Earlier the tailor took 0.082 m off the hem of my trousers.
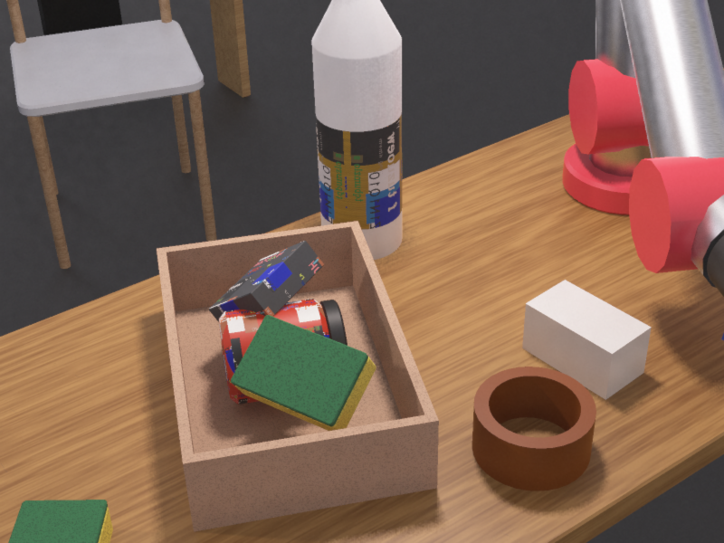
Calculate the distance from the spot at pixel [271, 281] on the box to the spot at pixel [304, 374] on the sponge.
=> 0.109 m
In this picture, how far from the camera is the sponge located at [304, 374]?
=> 0.899 m
